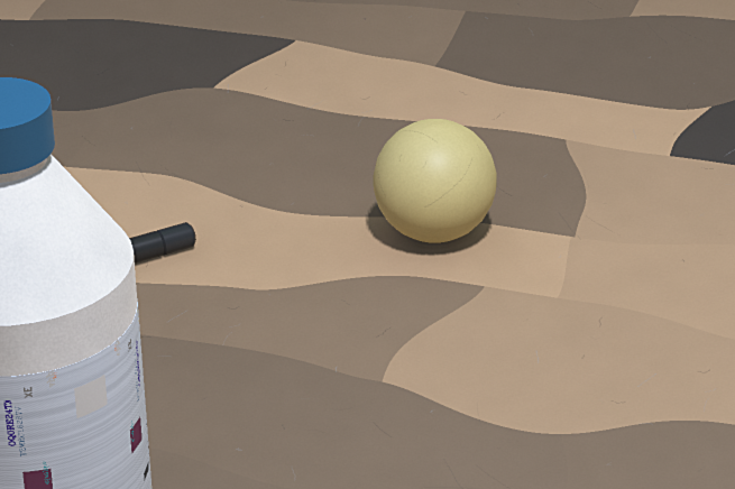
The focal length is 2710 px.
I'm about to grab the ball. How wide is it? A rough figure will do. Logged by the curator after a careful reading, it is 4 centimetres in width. 4 centimetres
